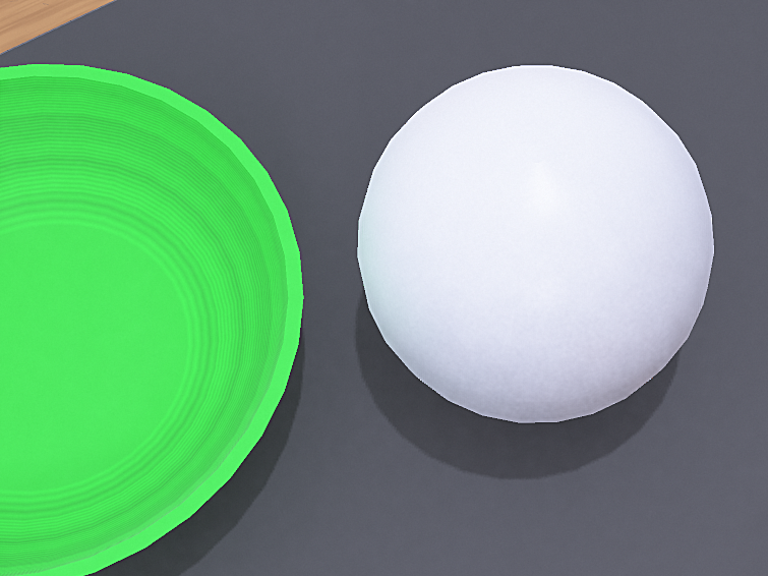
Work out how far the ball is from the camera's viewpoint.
That's 26 cm.
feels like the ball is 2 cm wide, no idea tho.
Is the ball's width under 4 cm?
No
